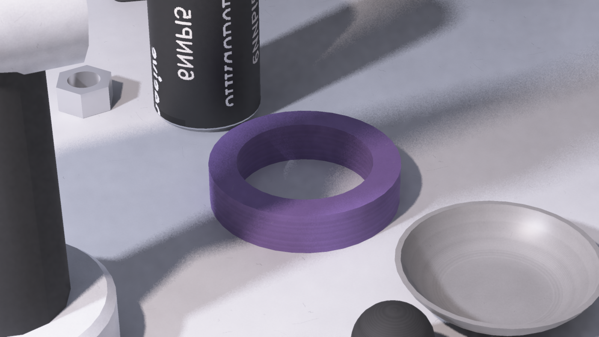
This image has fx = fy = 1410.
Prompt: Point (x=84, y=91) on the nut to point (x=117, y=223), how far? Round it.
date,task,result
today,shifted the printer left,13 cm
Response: Approx. 12 cm.

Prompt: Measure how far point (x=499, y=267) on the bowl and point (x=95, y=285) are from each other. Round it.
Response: Approx. 21 cm.

